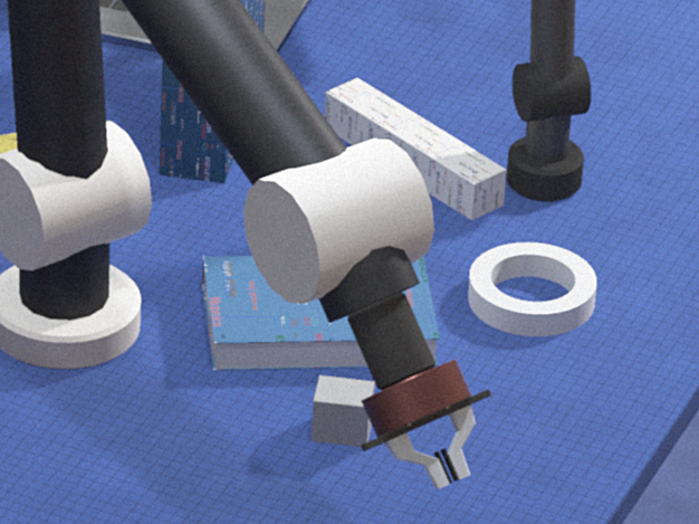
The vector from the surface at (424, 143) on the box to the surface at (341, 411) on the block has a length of 0.4 m.
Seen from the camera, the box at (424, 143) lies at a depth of 4.3 m.
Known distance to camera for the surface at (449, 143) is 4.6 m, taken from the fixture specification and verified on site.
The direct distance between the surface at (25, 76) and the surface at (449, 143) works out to 0.6 m.
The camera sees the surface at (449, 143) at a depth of 4.6 m.
